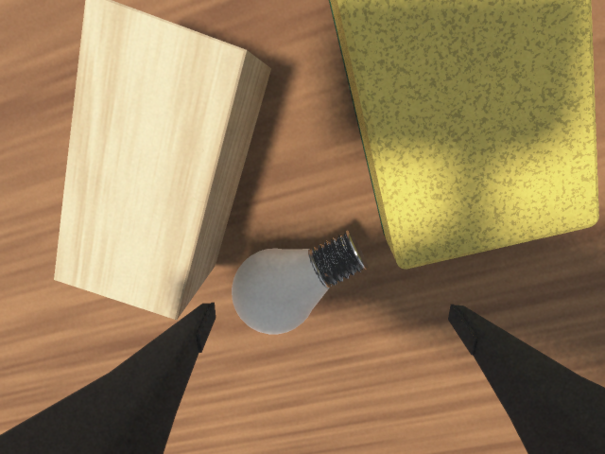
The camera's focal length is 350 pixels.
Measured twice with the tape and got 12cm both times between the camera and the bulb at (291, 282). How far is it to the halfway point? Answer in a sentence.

It works out to 6cm.

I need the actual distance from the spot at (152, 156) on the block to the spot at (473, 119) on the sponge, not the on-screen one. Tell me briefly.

8.8cm

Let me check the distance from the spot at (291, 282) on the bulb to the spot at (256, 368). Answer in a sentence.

I get 7cm.

